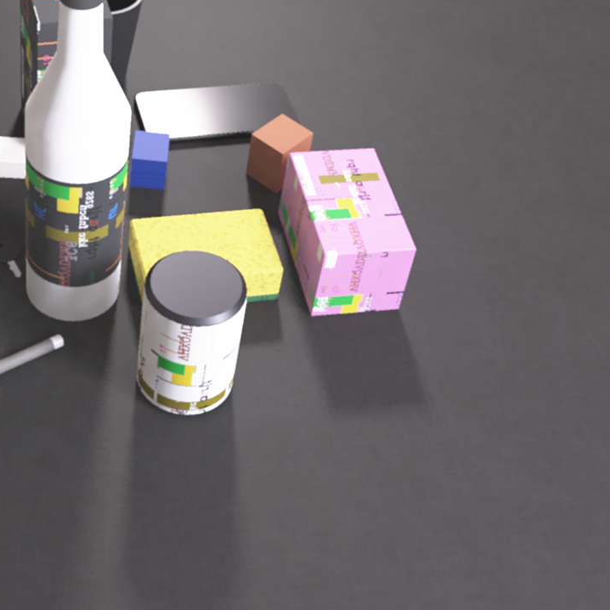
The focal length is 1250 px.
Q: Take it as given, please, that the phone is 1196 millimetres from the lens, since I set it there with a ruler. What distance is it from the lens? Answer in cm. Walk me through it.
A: Depth = 119.6 cm (your figure)
There's nothing to calculate: the depth is 119.6 cm.
